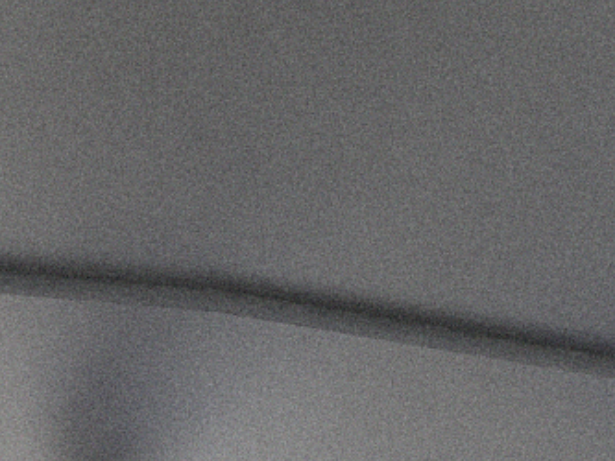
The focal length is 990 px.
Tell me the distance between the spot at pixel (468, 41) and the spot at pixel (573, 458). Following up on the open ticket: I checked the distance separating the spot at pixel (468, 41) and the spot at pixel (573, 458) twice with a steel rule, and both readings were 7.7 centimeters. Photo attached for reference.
7.7 centimeters
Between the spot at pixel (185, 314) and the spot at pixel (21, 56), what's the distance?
about 4.7 centimeters
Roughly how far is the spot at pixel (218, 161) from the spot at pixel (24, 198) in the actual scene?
about 3.1 centimeters
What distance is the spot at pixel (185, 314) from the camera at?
about 16.4 centimeters
